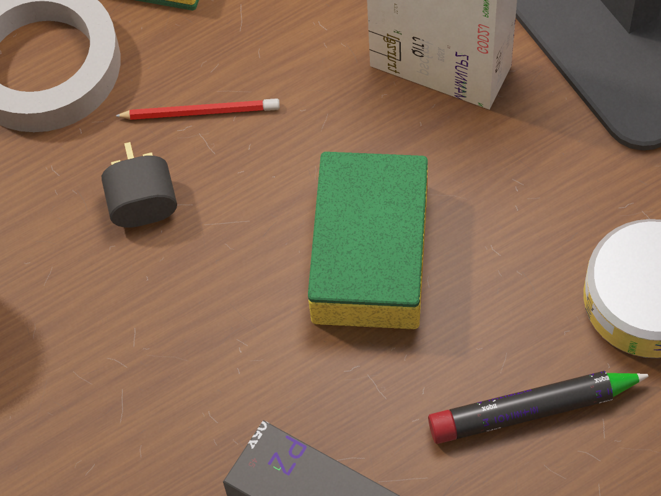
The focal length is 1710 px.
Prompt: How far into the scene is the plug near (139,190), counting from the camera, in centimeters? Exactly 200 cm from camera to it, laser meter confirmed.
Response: 200 cm.

